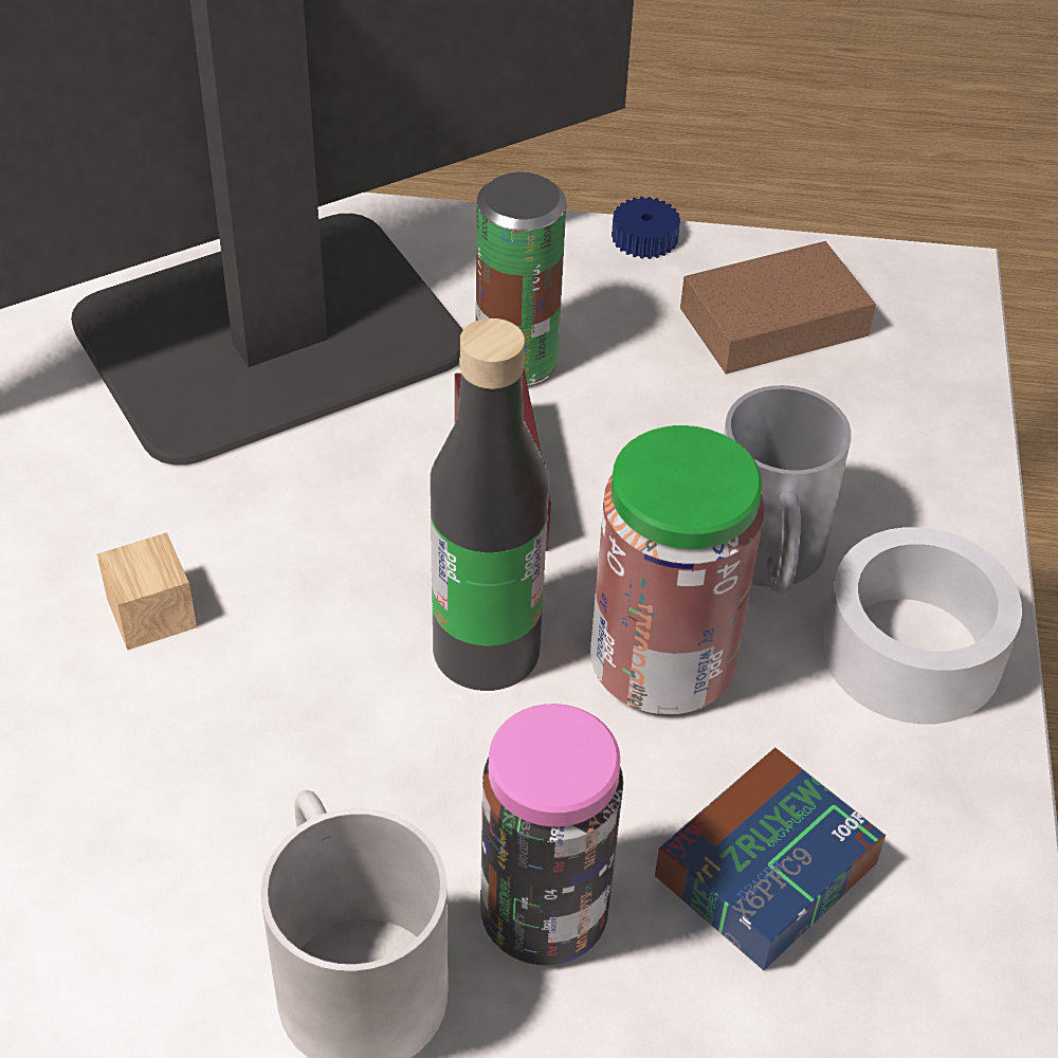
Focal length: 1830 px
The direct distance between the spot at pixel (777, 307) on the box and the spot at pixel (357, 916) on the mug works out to 49.9 centimeters.
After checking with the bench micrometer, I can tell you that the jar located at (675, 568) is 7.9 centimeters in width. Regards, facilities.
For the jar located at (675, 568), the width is 7.9 centimeters.
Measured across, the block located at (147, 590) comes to 4.3 centimeters.
